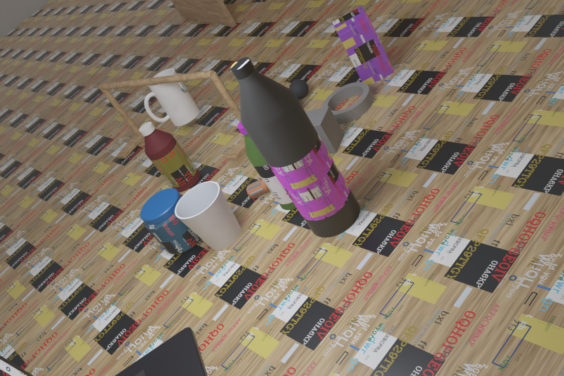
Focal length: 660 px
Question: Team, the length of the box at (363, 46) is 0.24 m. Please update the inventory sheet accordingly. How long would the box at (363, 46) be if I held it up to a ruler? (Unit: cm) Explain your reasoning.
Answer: Real size = 24.0 cm (given)
Answer: 24.0 cm
